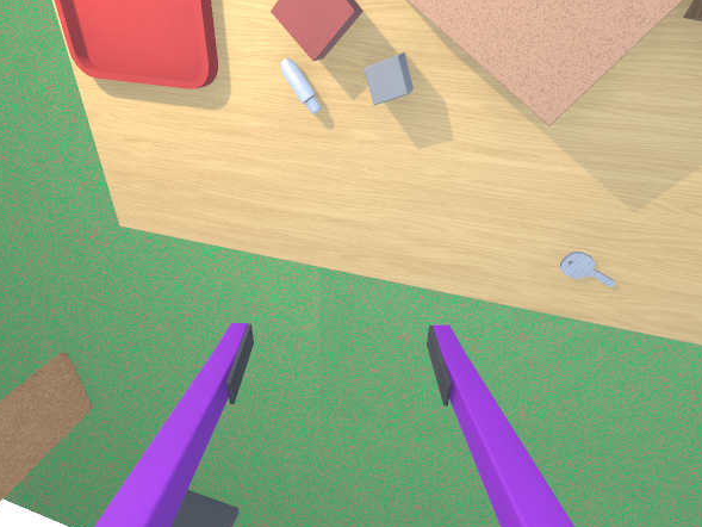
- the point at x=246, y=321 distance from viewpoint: 1590 millimetres
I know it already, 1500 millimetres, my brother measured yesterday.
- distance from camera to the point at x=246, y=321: 1500 millimetres
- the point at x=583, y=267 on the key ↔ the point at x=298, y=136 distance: 291 millimetres
